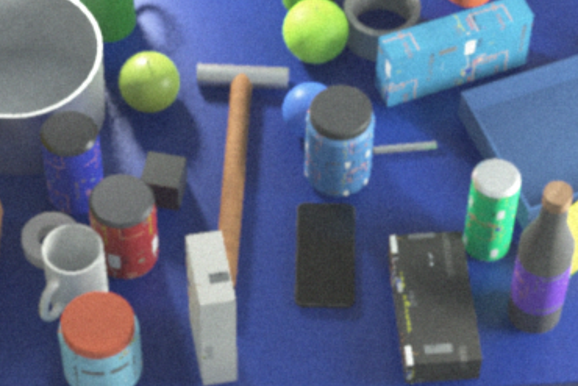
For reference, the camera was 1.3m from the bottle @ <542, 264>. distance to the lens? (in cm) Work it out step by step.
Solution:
Depth ≈ 130.0 cm (from the question)
There's nothing to calculate: the depth is 130.0 cm.
